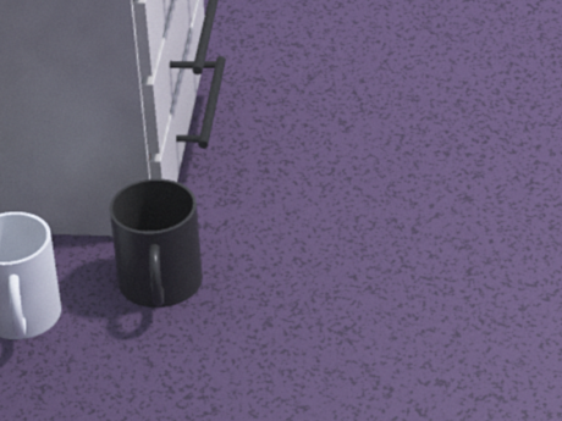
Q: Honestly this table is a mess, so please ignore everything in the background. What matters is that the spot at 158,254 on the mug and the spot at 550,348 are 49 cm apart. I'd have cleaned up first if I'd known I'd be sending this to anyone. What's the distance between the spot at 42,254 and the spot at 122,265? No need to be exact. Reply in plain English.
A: Straight line: 12 cm.
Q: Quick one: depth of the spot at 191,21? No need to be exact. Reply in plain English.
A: 273 cm.
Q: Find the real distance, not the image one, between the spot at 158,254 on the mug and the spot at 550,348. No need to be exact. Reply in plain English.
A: 49 cm, going by the figure you gave.
